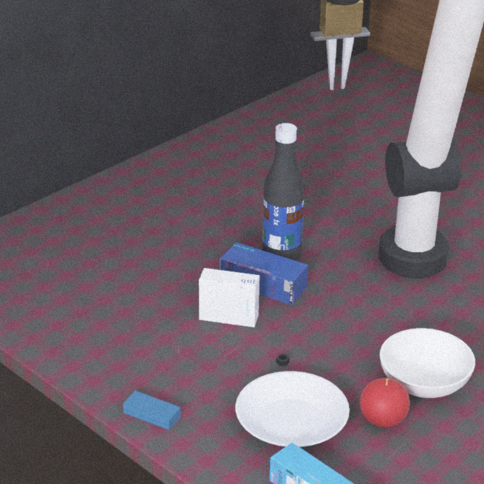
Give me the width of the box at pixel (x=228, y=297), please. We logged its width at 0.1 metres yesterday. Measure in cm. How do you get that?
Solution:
True span ≈ 10.0 cm (from the question)
Answer: 10.0 cm
